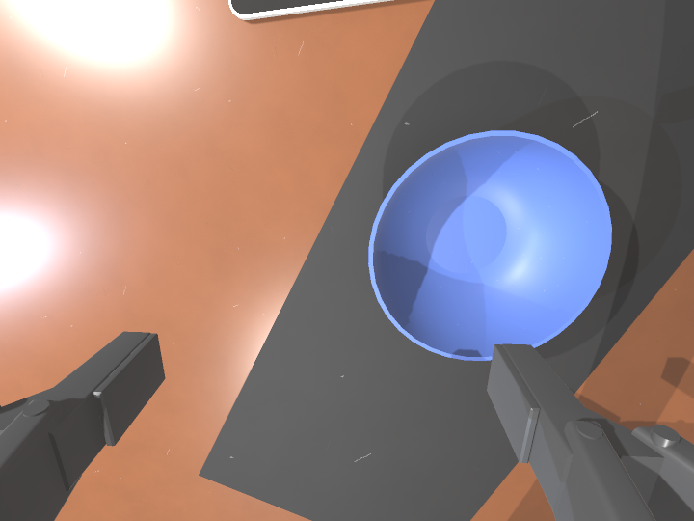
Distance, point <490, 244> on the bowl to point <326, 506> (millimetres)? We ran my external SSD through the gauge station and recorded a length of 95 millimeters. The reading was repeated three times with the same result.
315
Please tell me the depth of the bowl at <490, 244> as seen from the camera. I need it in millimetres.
316
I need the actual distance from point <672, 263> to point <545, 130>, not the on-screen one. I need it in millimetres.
156
